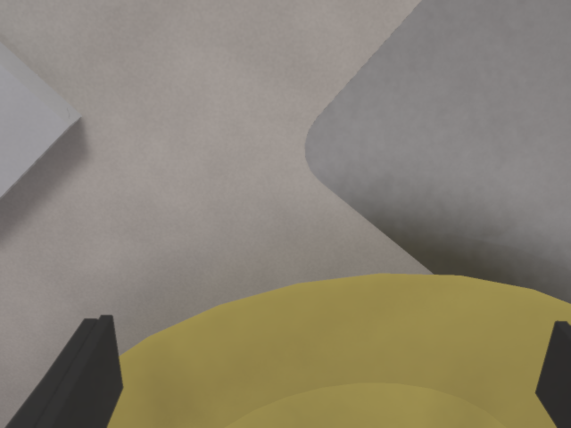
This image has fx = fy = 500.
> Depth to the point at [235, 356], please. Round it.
The point at [235, 356] sits about 14 centimeters away.
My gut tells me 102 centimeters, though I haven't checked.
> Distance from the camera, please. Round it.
14 centimeters or so.
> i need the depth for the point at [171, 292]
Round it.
Estimated at 15 centimeters.
